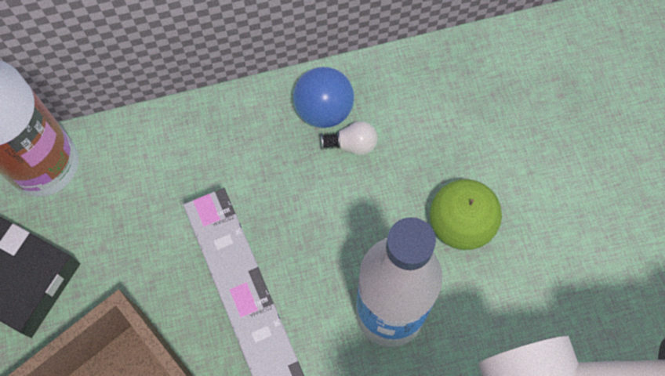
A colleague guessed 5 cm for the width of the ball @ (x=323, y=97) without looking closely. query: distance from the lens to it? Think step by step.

Actual size ~ 5.5 cm
Edges: (302, 118), (345, 76)
Size in pixels = sqrt((345 - 302)**2 + (118 - 76)**2) = 60 px
Focal length ~ 830 px
Distance from the camera = focal length * actual size / size in pixels = 830 * 5.5 / 60 = 76.1 cm
